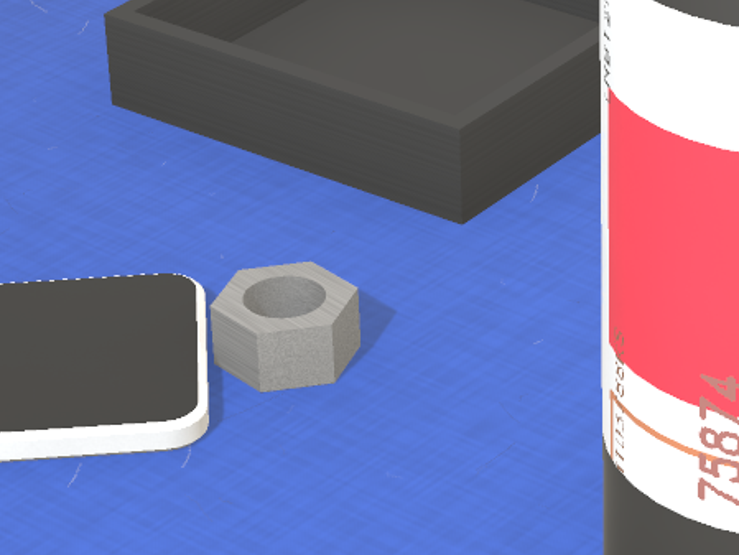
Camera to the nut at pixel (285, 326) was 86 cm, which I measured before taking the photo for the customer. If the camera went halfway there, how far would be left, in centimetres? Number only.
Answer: 43
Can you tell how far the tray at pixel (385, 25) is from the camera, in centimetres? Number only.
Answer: 105.6
